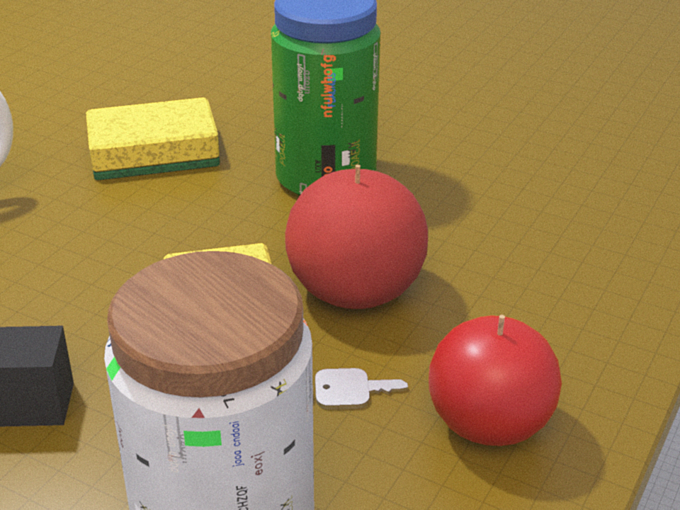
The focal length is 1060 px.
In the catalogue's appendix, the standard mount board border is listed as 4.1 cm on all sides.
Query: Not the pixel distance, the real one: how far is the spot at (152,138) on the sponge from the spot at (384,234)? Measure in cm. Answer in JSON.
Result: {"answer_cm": 22}
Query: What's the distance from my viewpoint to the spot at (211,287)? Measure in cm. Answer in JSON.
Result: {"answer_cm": 39.9}
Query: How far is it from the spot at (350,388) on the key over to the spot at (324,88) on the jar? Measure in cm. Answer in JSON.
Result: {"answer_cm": 19.3}
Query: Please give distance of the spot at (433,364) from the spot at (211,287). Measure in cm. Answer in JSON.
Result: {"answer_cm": 14.2}
